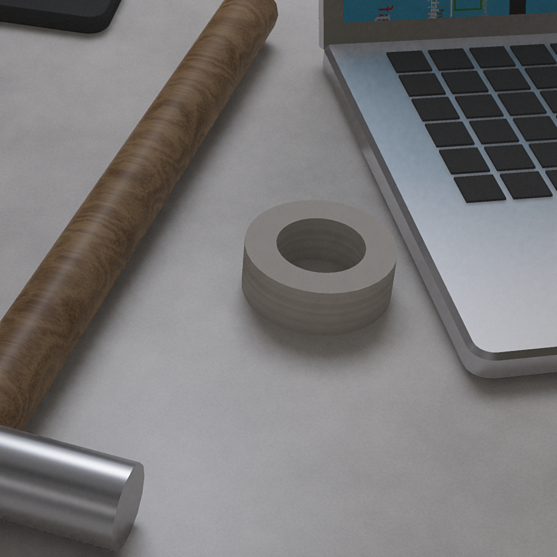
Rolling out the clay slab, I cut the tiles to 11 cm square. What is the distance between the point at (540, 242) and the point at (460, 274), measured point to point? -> ~3.9 cm.
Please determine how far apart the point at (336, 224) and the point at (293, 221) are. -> ~1.6 cm.
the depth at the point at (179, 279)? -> ~56.1 cm.
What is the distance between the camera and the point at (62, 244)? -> ~53.2 cm.
